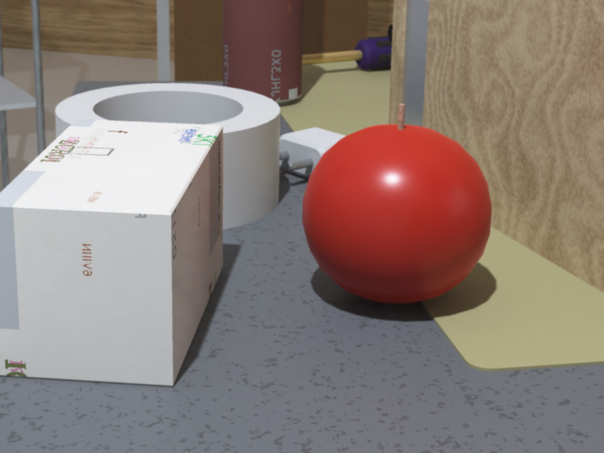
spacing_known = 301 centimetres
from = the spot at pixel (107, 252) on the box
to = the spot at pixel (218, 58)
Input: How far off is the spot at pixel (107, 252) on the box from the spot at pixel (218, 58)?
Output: According to the information above, 301 centimetres.
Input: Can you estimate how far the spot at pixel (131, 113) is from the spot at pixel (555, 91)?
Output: Straight line: 27.9 centimetres.
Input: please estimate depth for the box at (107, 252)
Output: 53 centimetres.
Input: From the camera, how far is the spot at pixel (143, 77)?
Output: 495 centimetres.
